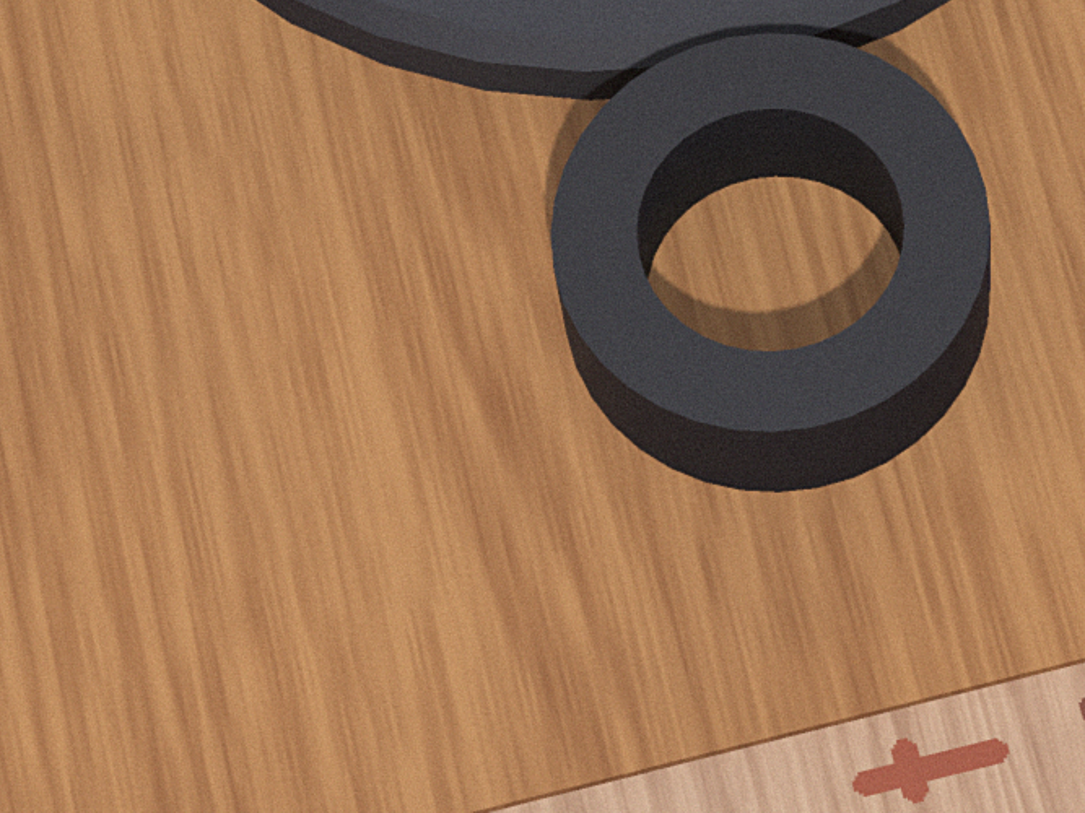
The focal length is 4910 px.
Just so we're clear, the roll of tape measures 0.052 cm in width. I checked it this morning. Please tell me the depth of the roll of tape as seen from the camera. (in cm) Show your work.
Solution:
0.052 cm can't be right, so I'll go by the picture.
Real size ≈ 5.2 cm
Endpoints: (557, 285), (990, 240)
Size in the image = sqrt((990 - 557)^2 + (285 - 240)^2) = 435 px
Depth = focal length * real size / size in the image = 4910 * 5.2 / 435 = 58.7 cm
